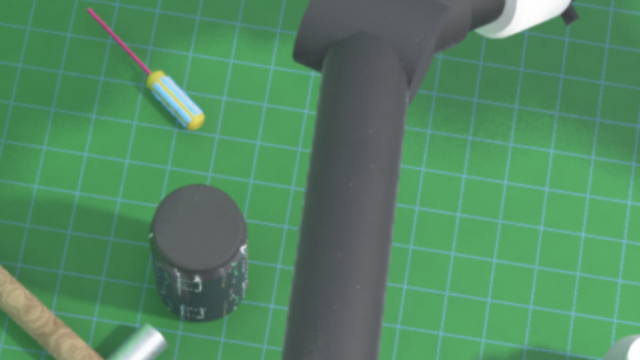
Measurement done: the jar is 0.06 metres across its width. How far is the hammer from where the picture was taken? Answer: roughly 1.33 metres
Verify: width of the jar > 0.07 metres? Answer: no
